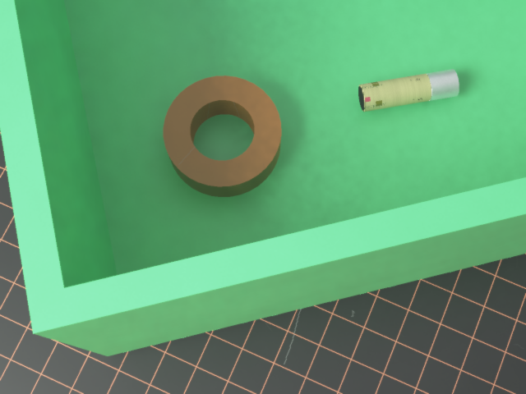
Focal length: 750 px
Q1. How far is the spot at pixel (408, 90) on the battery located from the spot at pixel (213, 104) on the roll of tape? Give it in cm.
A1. About 10 cm.

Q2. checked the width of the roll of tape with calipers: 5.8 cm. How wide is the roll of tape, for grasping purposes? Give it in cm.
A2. 5.8 cm.

